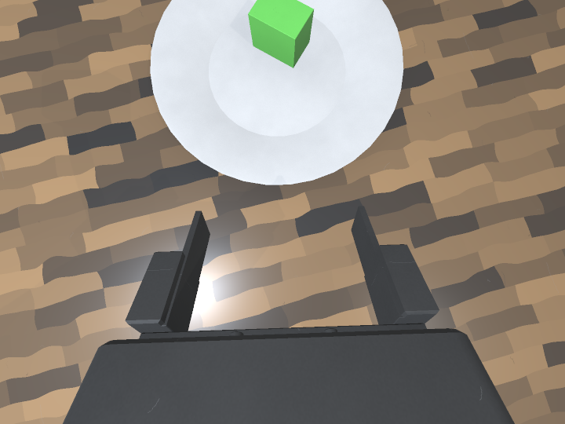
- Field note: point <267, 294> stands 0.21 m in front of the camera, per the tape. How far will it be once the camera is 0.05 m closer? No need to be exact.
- 0.16 m.
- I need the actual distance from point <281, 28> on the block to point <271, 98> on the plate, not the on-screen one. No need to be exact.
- Around 0.05 m.
